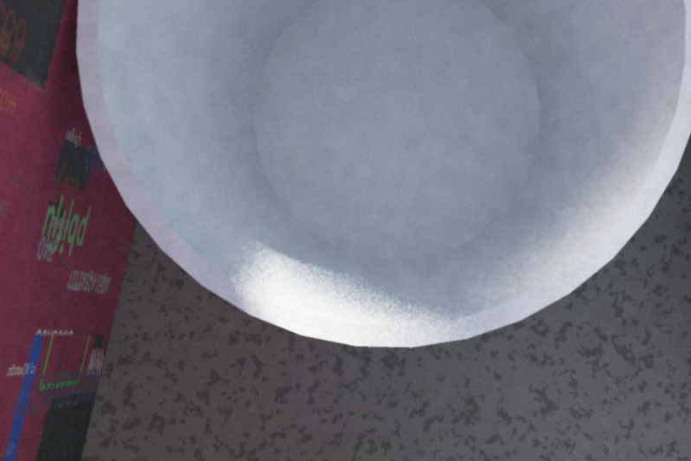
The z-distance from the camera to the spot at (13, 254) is 20.2 cm.
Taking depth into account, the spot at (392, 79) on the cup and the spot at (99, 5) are 8.9 cm apart.
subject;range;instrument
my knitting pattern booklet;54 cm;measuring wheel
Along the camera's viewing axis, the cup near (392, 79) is 27.7 cm out.
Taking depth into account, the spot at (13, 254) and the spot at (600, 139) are 9.7 cm apart.
